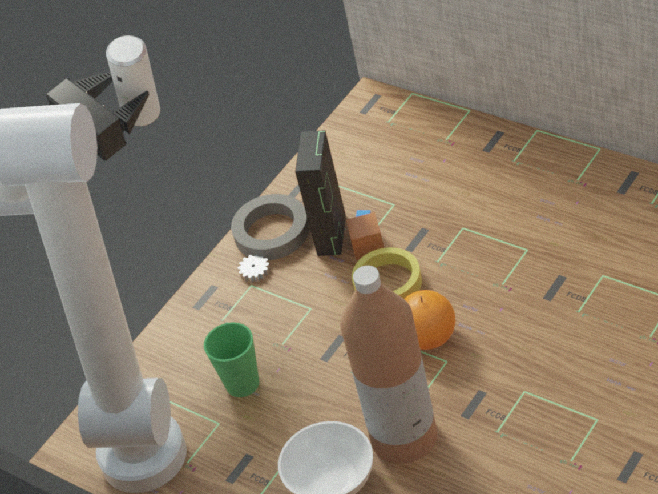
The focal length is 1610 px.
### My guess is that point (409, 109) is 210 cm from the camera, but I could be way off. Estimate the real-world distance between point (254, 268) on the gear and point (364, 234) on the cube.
Roughly 17 cm

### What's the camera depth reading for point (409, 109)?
Roughly 253 cm

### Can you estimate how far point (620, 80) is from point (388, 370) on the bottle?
Roughly 62 cm

